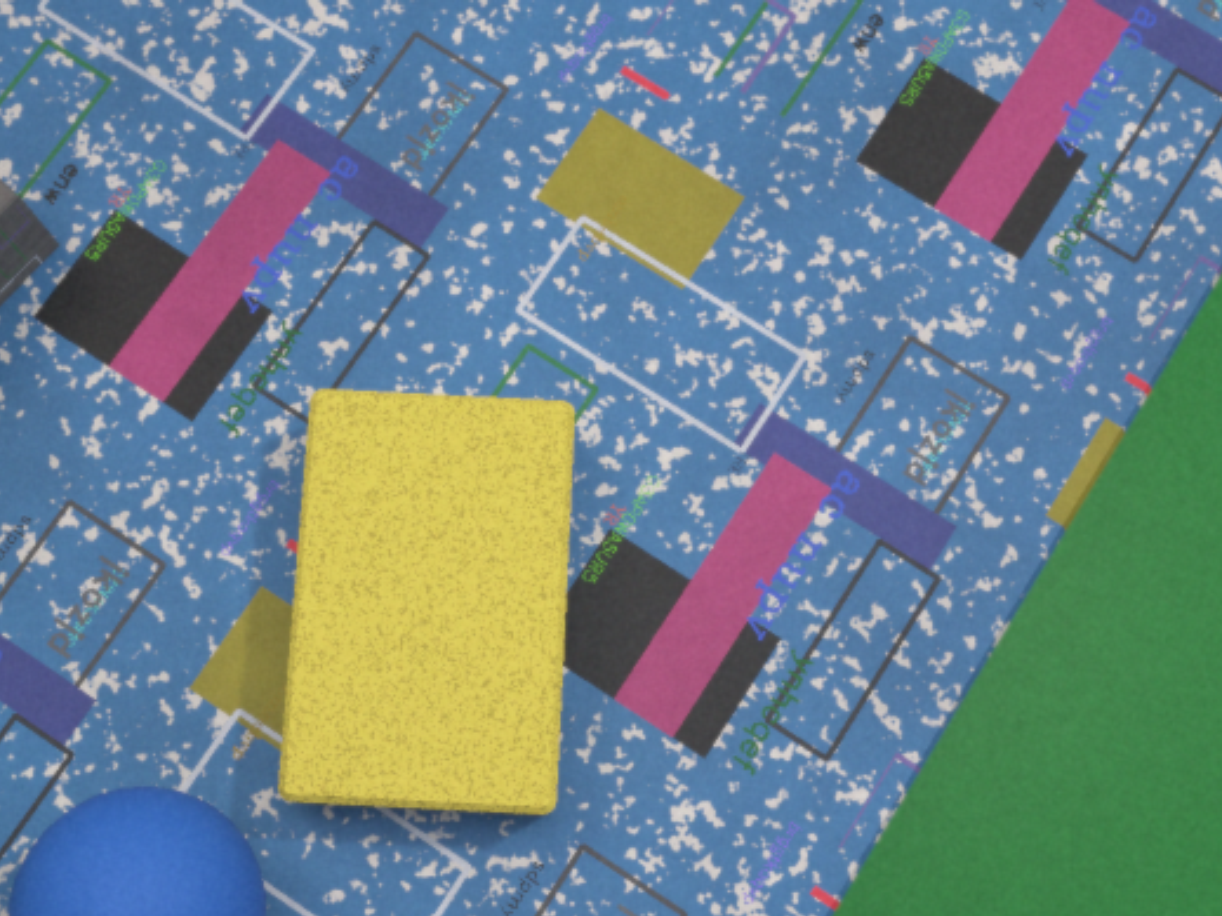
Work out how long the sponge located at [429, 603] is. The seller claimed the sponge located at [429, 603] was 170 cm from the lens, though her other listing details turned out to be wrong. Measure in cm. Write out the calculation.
Depth ≈ 38.4 cm
Opposite edges: (416, 806), (437, 394)
Size in the image = √((437 - 416)² + (806 - 394)²) = 413 px
Focal length ≈ 1430 px
Actual size = depth × size in the image / focal length = 38.4 × 413 / 1430 = 11.1 cm
